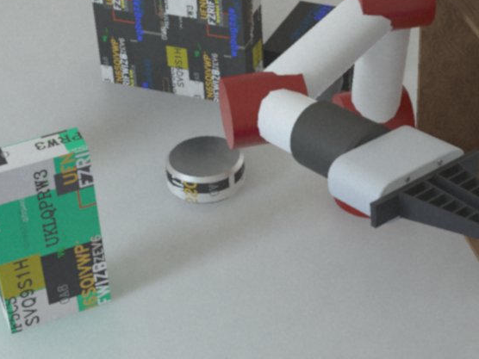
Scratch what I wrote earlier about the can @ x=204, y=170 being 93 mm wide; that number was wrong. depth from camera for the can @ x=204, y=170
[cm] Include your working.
True span ≈ 8.2 cm
Opposite edges: (166, 172), (244, 167)
Apparent span = √((244 − 166)² + (172 − 167)²) = 78 px
Focal length ≈ 1150 px
Depth = focal length × true span / apparent span = 1150 × 8.2 / 78 = 120.9 cm
